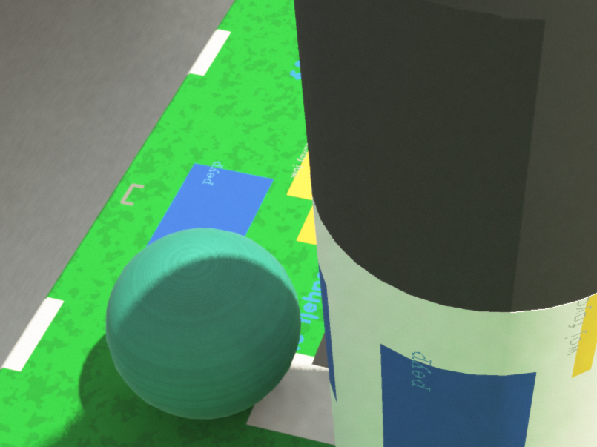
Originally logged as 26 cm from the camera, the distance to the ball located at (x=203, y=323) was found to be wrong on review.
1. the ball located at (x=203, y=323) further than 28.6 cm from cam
Yes
